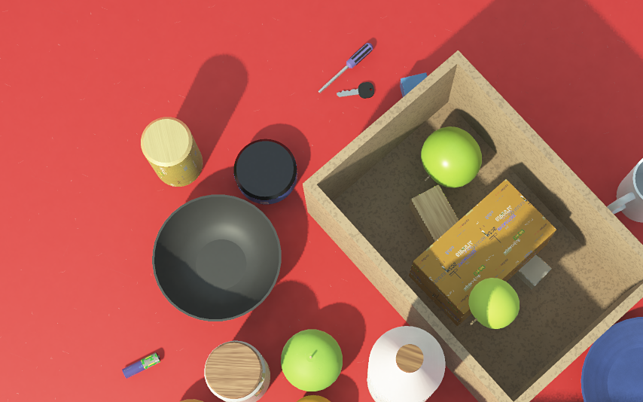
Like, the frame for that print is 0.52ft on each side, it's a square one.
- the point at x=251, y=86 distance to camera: 5.8ft.
